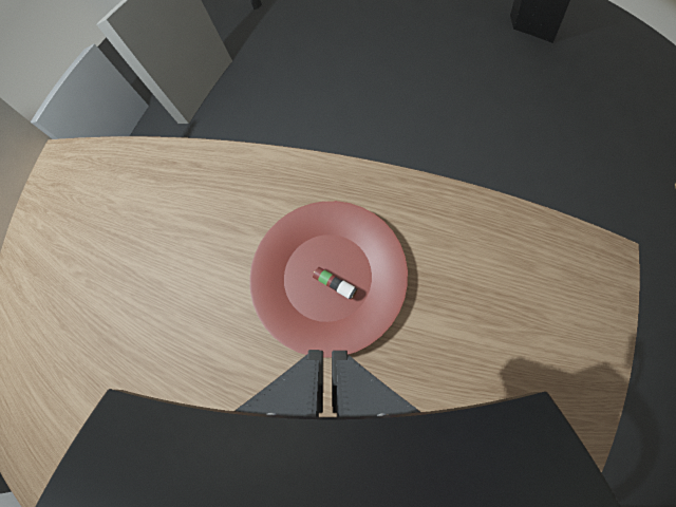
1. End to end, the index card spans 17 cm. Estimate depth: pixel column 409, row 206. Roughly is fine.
35 cm
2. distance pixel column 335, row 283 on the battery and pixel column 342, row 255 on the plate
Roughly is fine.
4 cm
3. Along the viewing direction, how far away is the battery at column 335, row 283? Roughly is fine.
31 cm
